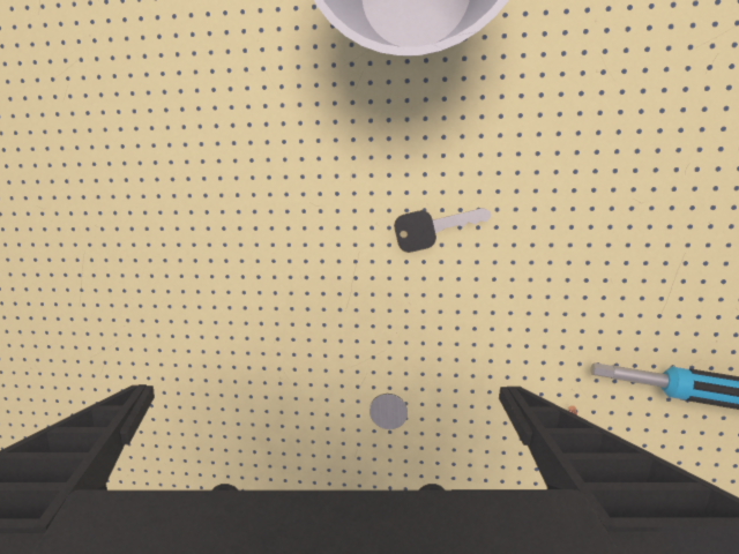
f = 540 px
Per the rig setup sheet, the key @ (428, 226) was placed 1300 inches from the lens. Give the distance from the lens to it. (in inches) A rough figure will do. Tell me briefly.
About 11 inches, going by the photo. Is 1300 inches a typo?
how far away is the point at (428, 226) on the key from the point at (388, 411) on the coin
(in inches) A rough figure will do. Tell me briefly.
Estimated: 4 inches.
